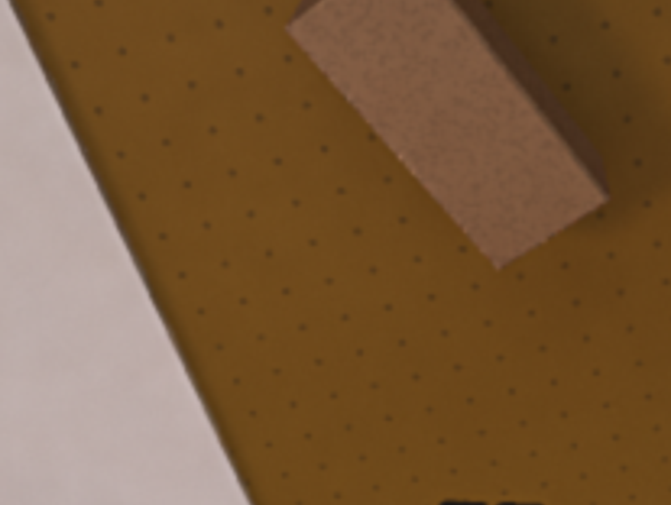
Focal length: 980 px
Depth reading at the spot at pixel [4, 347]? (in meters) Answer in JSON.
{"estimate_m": 0.241}
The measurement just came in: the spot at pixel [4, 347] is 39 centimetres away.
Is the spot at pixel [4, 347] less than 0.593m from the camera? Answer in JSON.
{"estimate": true}
